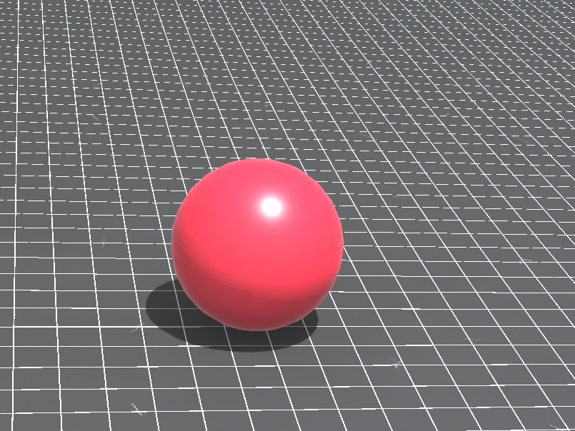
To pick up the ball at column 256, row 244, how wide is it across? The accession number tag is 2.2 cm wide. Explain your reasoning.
Depth ~ 44.9 cm
Opposite edges: (171, 244), (343, 244)
Size in pixels = 343 - 171 = 172 px
Focal length ~ 1400 px
True size = depth * size in pixels / focal length = 44.9 * 172 / 1400 = 5.5 cm
